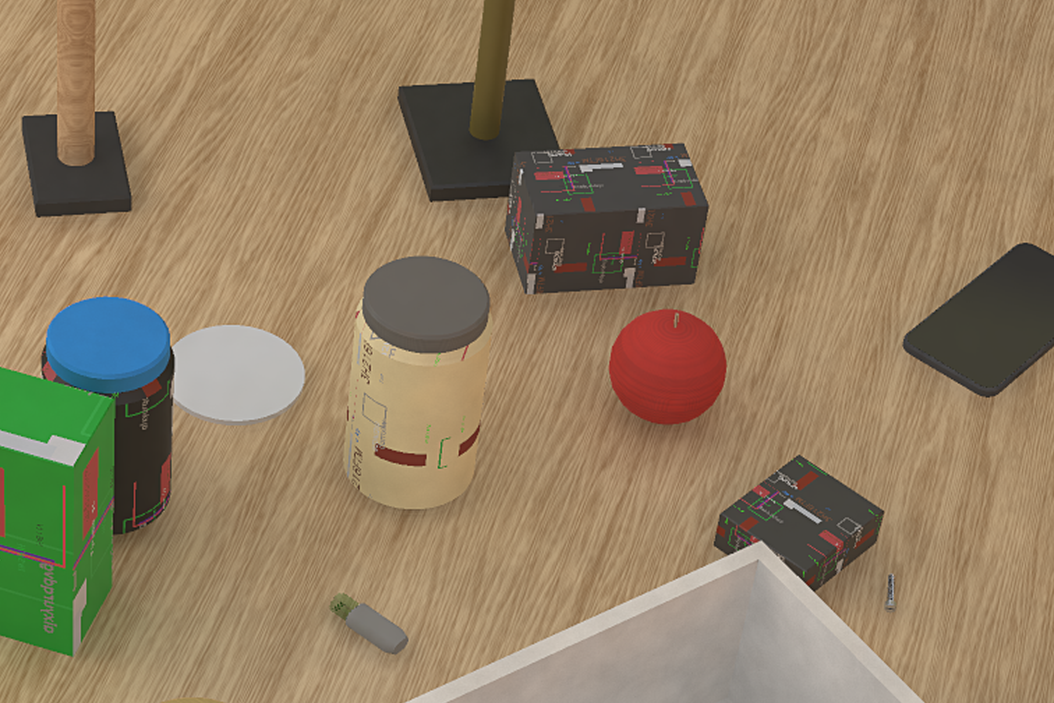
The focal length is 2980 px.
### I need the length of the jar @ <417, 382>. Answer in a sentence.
Along its longest axis, the jar @ <417, 382> measures 0.5 ft.

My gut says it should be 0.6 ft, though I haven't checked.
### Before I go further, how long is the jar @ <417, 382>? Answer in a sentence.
The span of the jar @ <417, 382> along its longest direction is 0.5 ft.

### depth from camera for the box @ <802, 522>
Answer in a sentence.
The distance between the lens and the box @ <802, 522> is 6 ft.

